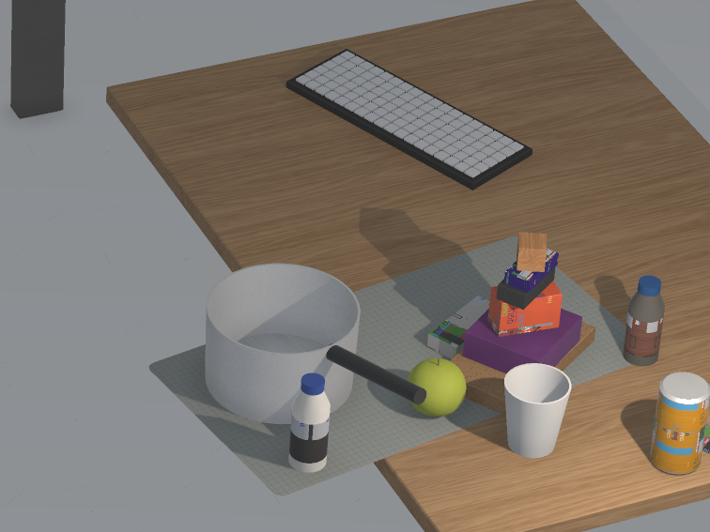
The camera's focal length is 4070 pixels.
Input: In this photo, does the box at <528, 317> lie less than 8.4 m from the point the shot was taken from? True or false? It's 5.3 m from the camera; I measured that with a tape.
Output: true
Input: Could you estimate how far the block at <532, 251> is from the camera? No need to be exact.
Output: The camera is 5.2 m from the block at <532, 251>.
